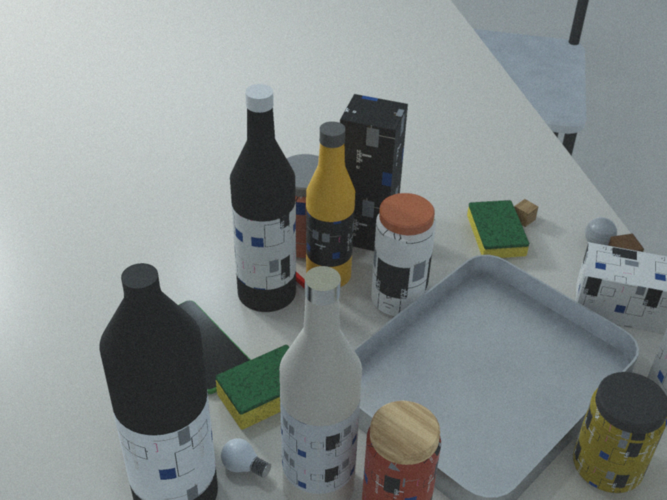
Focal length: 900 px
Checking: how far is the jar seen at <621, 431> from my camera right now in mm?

885 millimetres

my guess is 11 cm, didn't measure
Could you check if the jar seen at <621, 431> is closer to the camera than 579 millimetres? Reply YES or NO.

NO

